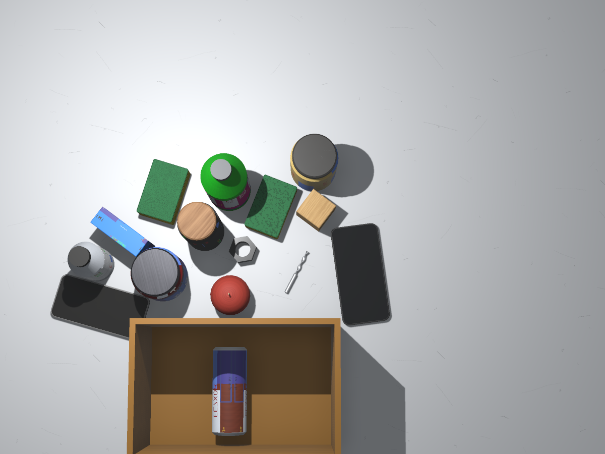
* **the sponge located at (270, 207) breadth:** 0.06m
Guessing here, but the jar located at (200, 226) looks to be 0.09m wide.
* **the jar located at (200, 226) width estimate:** 0.06m
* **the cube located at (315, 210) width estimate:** 0.05m
